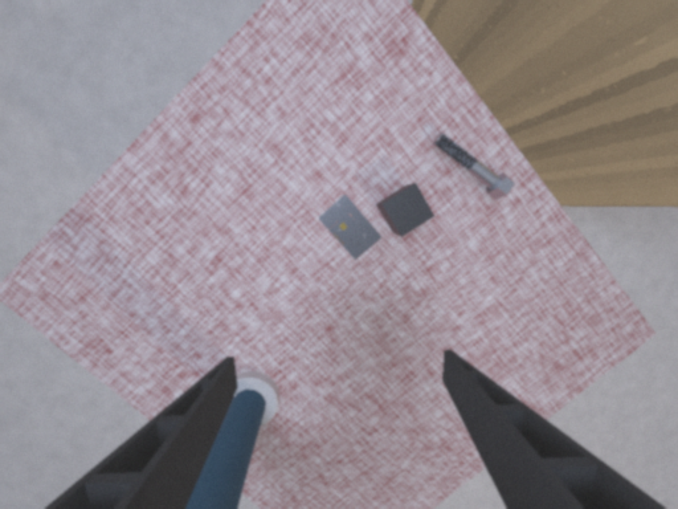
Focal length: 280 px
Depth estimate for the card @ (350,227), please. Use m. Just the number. 0.42
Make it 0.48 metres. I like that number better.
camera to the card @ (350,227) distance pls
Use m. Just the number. 0.42
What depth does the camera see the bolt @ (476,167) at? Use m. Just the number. 0.39
